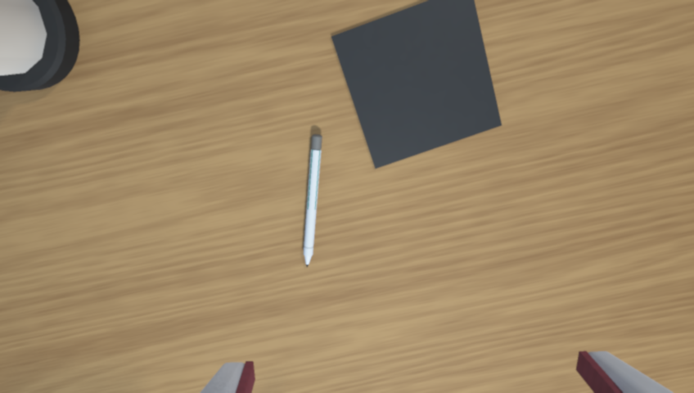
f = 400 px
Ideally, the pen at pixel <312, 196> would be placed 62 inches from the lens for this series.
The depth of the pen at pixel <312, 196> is 13 inches.
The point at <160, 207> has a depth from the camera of 14 inches.
